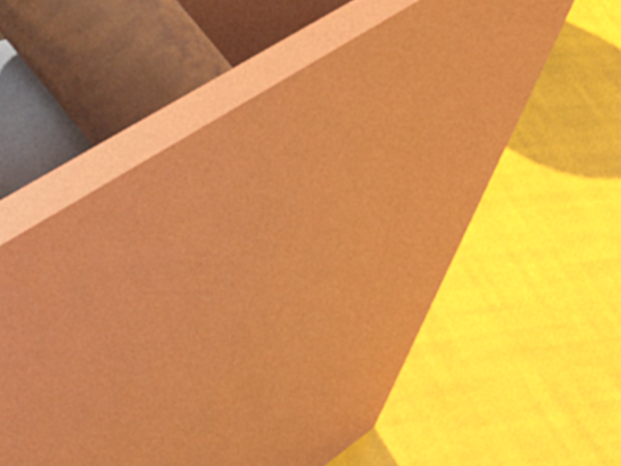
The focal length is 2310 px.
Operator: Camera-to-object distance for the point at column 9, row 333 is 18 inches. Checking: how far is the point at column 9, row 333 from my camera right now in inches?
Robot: Depth: 18 inches.
